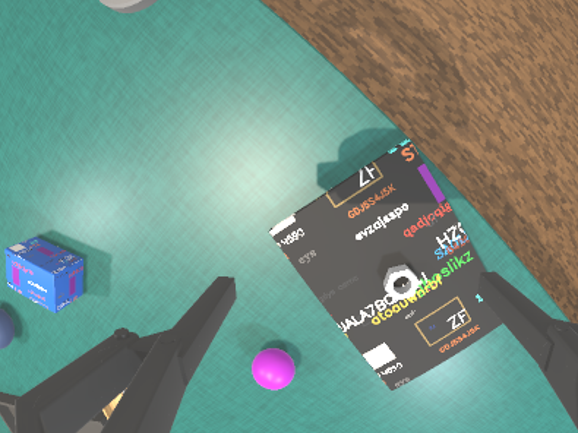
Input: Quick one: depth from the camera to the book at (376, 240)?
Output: 0.299 meters
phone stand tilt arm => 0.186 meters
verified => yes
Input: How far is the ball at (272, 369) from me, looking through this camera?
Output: 0.31 meters
